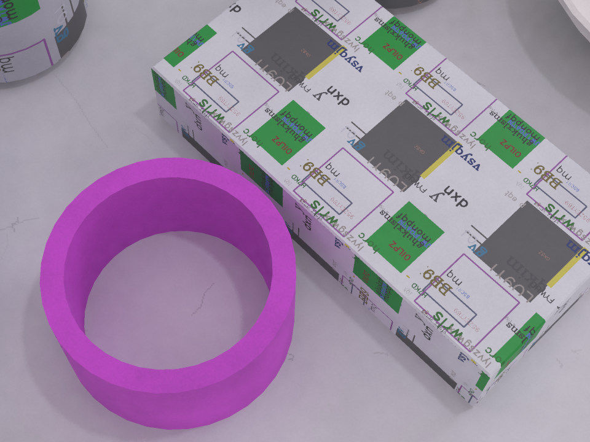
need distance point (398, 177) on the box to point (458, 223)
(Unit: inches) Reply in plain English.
Estimated: 1.2 inches.
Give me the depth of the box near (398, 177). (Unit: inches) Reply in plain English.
Roughly 16.8 inches from the viewpoint.
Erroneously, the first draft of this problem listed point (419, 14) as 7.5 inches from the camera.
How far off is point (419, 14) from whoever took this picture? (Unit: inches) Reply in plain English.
It's 20 inches away.
